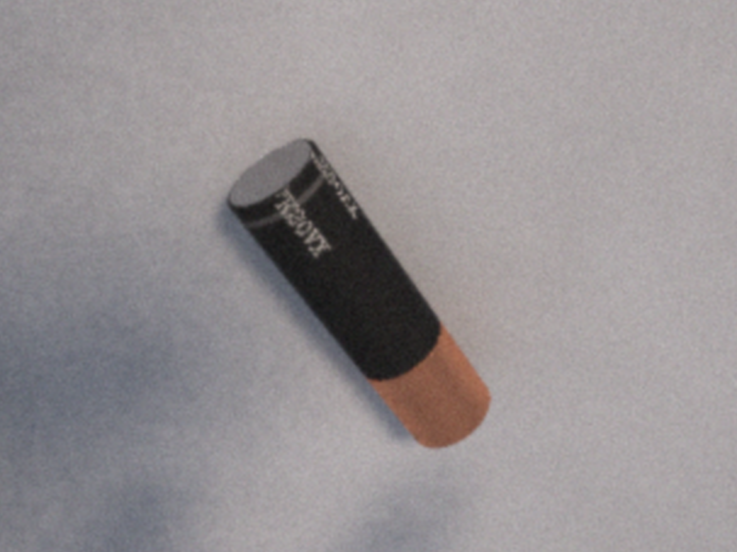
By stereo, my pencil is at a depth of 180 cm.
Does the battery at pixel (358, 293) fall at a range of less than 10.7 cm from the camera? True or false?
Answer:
False.
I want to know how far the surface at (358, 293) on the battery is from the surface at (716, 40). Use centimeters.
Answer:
Around 7.4 cm.
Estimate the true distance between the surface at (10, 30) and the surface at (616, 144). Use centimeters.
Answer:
Around 10.4 cm.
